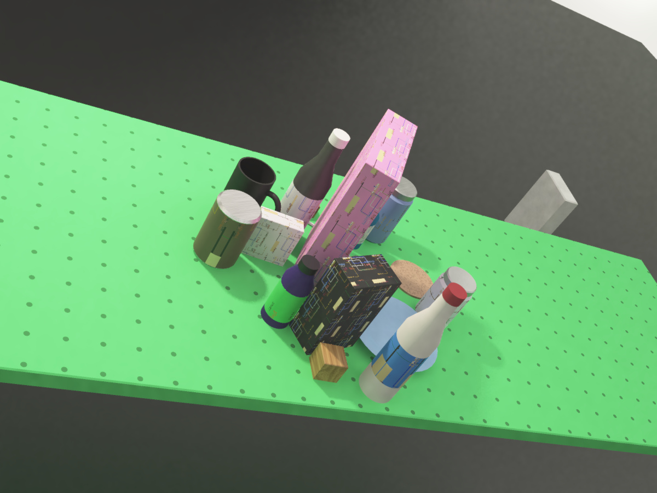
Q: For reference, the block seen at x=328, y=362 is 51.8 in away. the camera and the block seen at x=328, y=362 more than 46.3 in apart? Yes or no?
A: yes
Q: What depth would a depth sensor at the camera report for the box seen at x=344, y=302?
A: roughly 50.7 in
